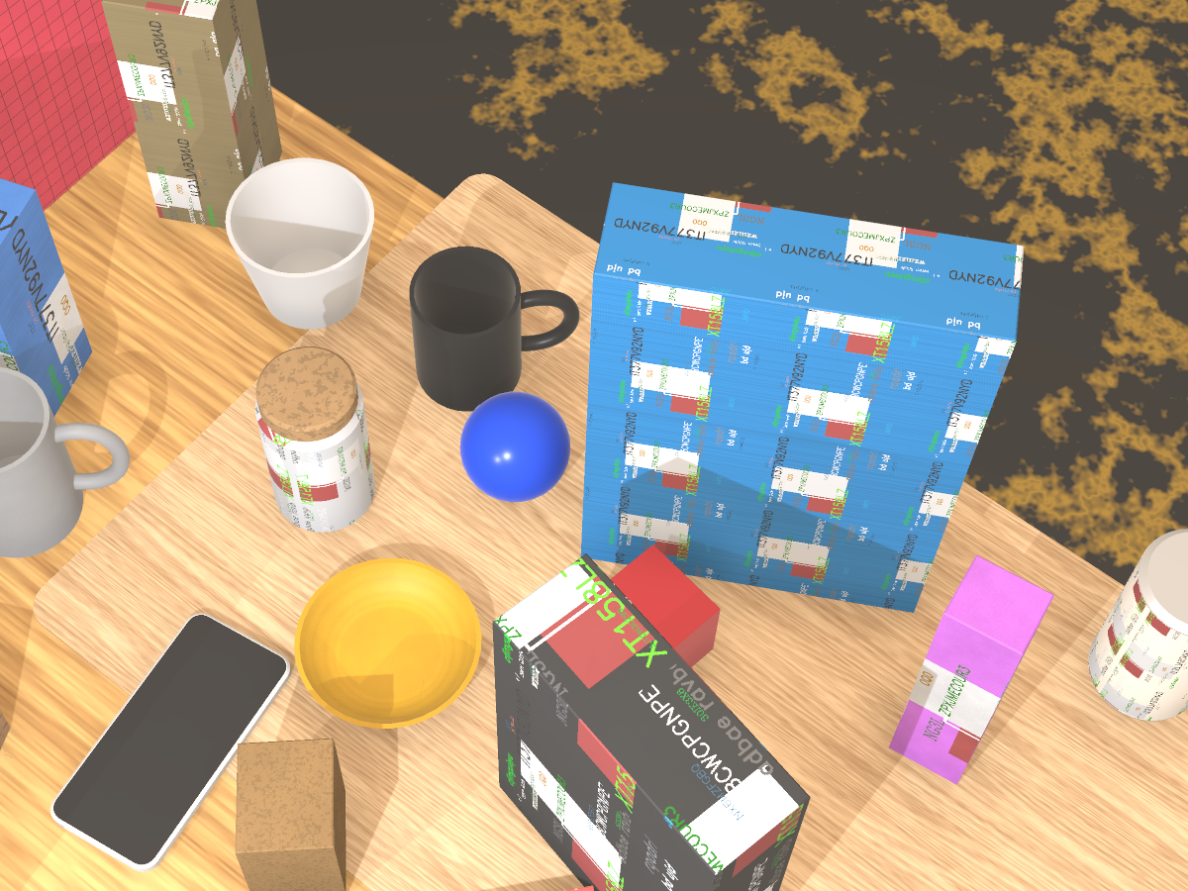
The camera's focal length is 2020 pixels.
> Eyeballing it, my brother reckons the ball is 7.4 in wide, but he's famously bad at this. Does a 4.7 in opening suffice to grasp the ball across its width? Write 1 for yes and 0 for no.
1
